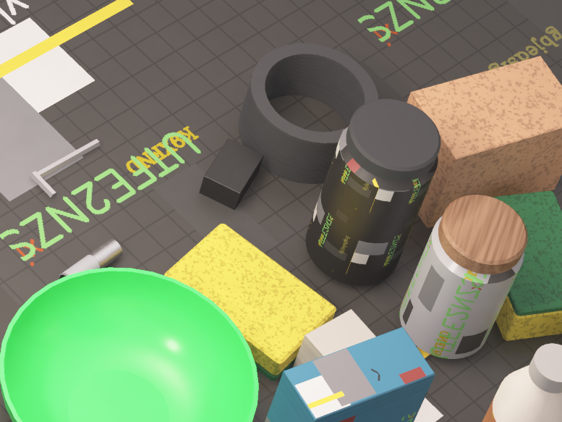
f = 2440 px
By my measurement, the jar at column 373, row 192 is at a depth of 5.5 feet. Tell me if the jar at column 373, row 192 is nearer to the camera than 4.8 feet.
no

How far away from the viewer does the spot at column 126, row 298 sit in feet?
That's 5.5 feet.

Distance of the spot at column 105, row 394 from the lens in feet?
5.4 feet from the camera.

